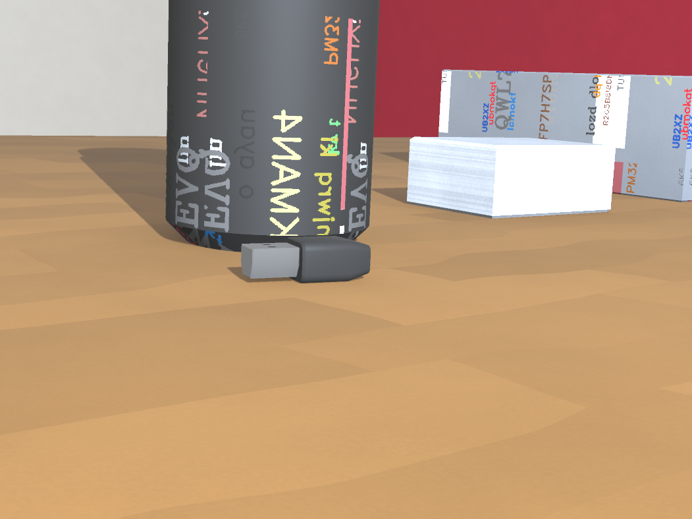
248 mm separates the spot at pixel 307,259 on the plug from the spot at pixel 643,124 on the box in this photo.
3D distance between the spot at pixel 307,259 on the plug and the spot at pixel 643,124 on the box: 248 mm
